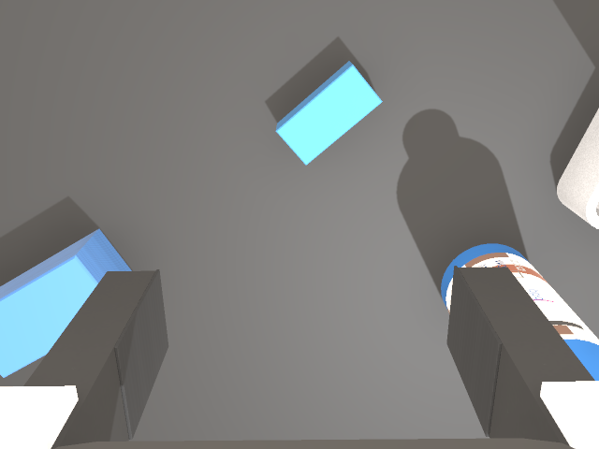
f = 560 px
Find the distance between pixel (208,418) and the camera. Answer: 43 centimetres
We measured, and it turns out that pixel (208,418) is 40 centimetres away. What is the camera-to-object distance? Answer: 40 centimetres
